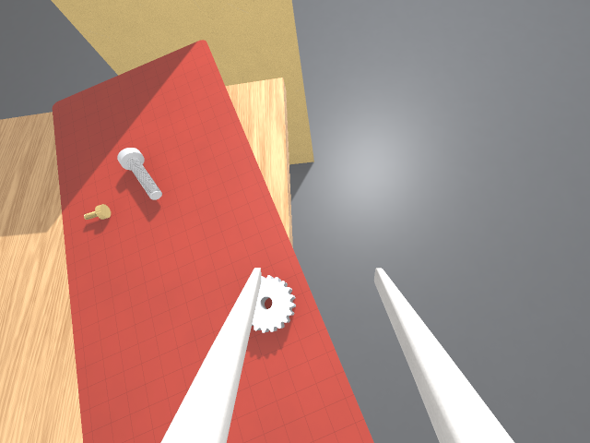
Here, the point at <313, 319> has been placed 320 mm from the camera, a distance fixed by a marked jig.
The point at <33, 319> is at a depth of 369 mm.
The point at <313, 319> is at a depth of 320 mm.
